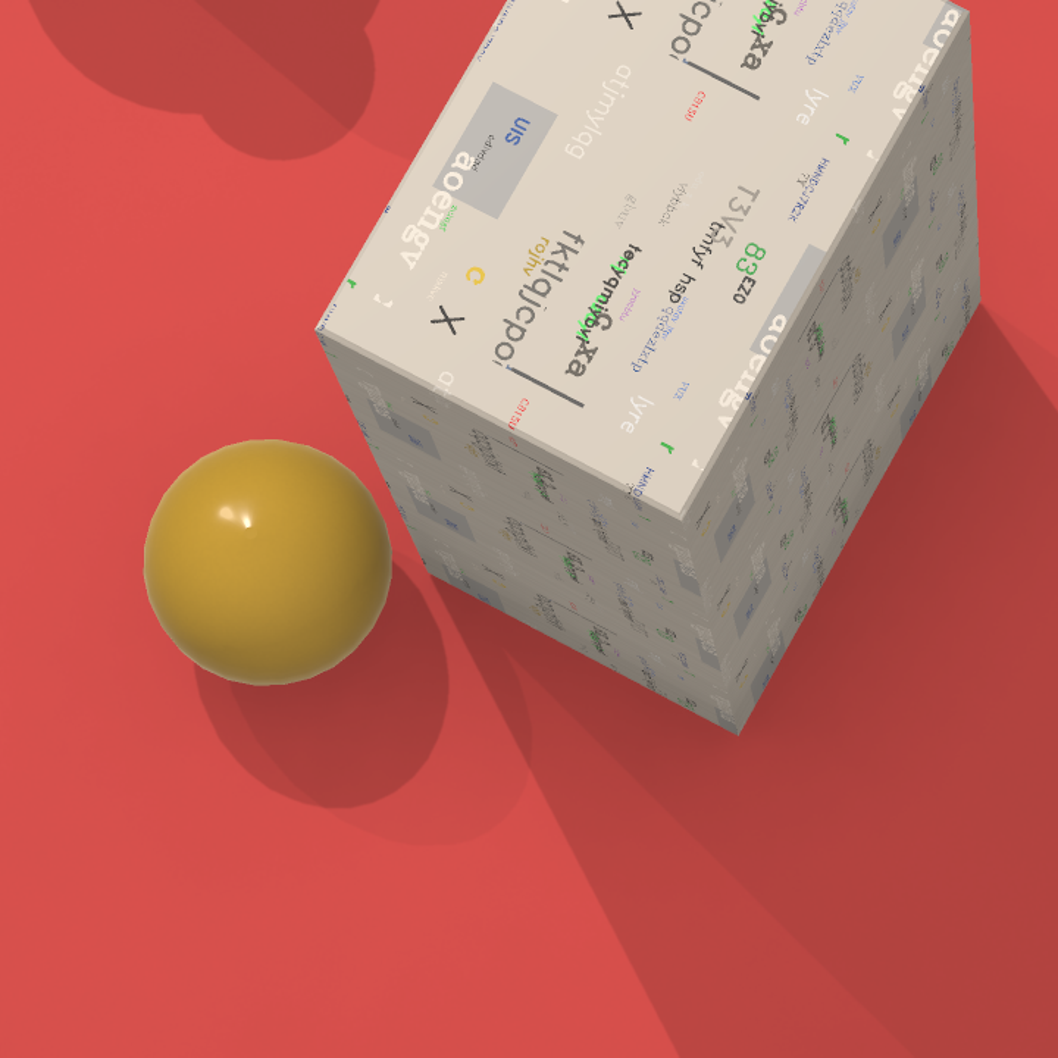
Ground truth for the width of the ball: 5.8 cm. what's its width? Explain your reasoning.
Actual size = 5.8 cm (your figure)
So the width is 5.8 cm.
